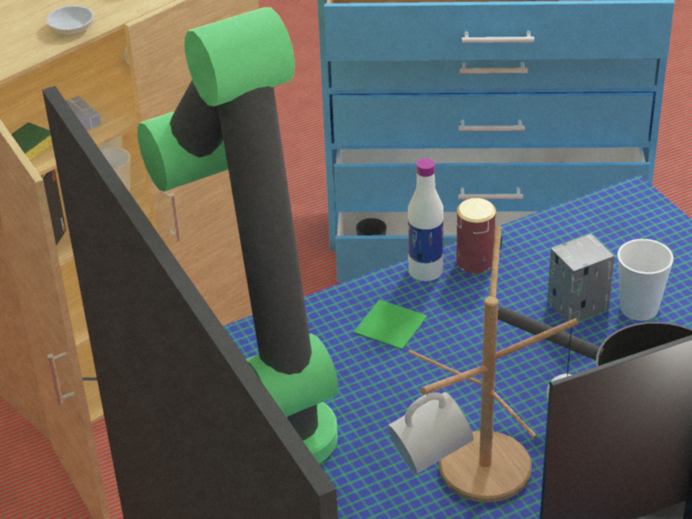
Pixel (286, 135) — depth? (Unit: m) approx. 4.29m
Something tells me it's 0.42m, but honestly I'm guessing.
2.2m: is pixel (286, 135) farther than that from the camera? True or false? true
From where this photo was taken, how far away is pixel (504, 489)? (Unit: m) approx. 2.25m
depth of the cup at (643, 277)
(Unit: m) approx. 2.48m
